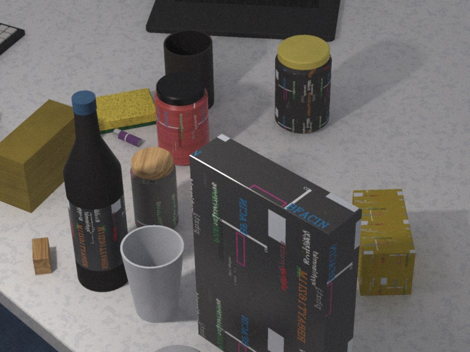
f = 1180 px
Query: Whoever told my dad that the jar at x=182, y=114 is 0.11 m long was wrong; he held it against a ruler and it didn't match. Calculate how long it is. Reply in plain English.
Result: Roughly 0.14 m.
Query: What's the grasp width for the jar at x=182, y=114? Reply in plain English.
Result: The jar at x=182, y=114: about 0.08 m.
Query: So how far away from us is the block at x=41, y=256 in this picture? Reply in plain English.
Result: 1.64 m, roughly.
